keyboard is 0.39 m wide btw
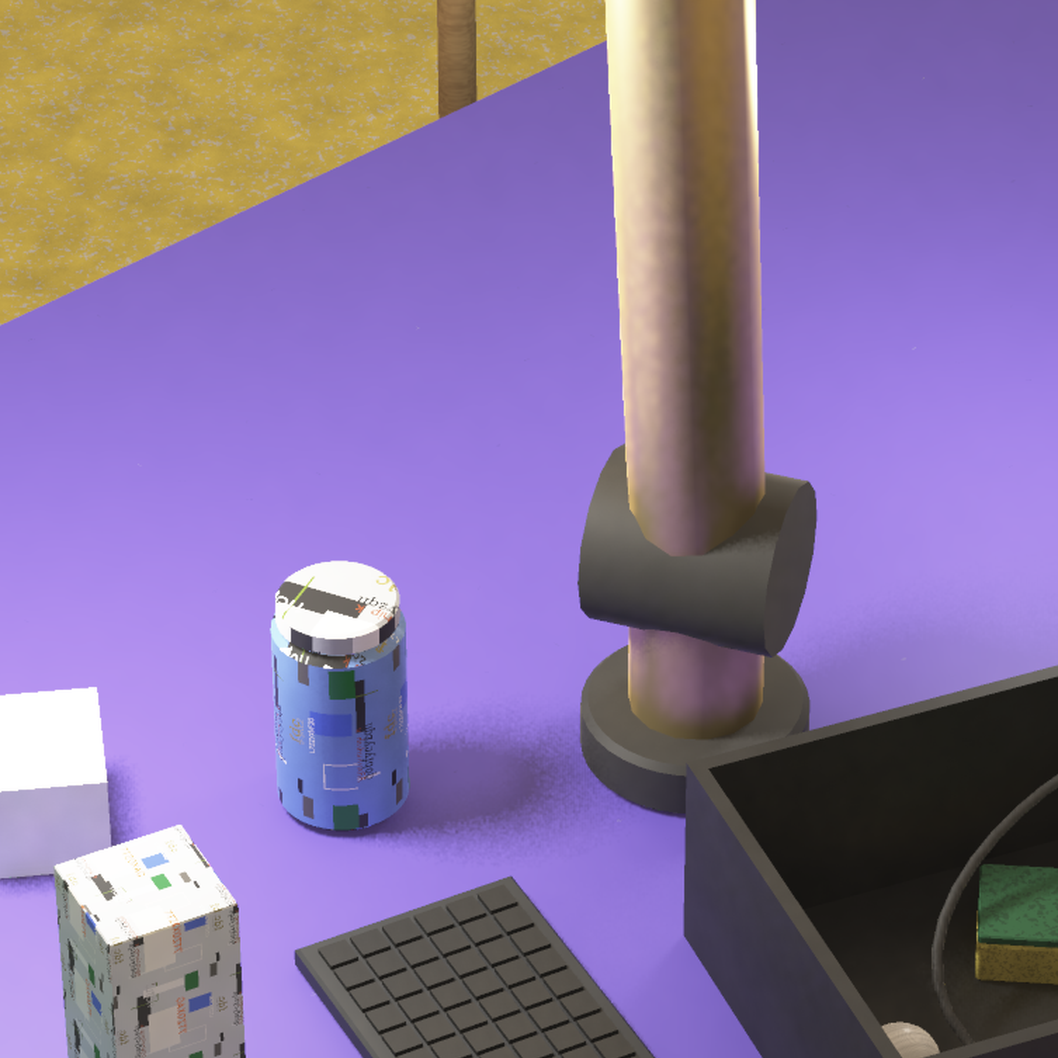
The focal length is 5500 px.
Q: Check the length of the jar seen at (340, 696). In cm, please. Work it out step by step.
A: Depth ≈ 298.9 cm
Endpoints: (336, 562), (344, 829)
Span in pixels = √((344 - 336)² + (829 - 562)²) = 267 px
Actual span = depth × span in pixels / focal length = 298.9 × 267 / 5500 = 14.5 cm
